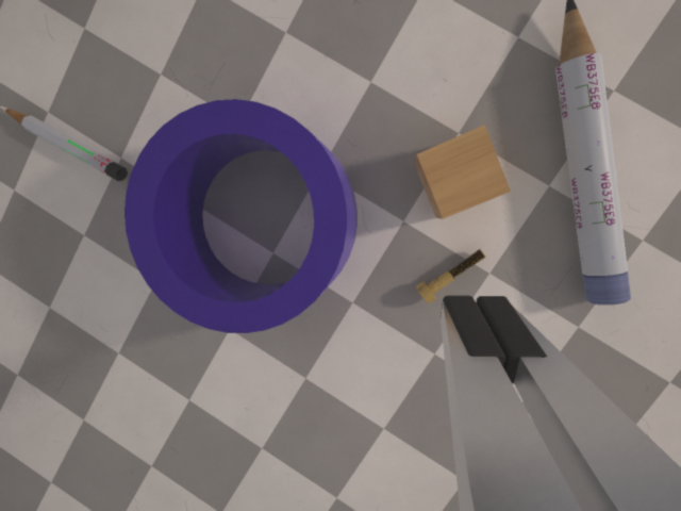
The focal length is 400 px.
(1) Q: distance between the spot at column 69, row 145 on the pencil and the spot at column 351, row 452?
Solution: Roughly 24.3 cm.
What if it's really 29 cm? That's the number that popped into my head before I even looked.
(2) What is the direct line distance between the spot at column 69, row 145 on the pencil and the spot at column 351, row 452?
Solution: I get 24.3 cm.
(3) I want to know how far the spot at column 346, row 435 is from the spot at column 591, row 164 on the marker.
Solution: Roughly 19.3 cm in a straight line.
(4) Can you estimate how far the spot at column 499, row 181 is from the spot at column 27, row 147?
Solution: I get 27.2 cm.
